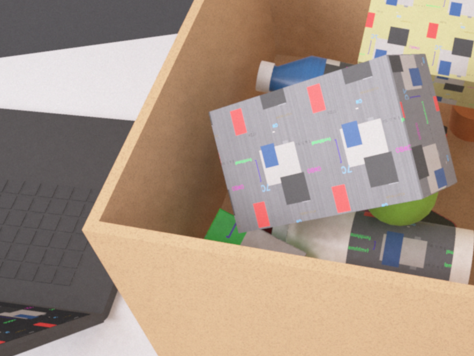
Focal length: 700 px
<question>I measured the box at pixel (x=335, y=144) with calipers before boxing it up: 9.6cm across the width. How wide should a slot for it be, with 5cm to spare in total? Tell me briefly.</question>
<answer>That comes to 14.6cm.</answer>
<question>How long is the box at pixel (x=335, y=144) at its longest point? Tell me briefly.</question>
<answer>It's 16.9cm long.</answer>
